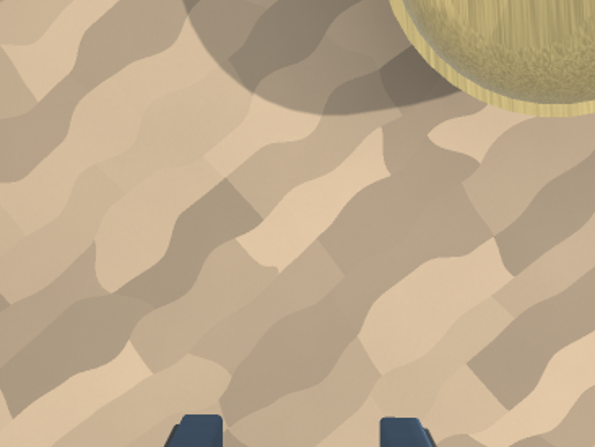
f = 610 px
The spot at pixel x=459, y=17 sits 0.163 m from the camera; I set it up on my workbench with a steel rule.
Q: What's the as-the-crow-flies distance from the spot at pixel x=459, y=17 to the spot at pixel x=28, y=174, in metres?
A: 0.127
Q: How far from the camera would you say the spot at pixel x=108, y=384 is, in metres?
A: 0.177
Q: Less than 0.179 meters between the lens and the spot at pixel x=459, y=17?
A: yep
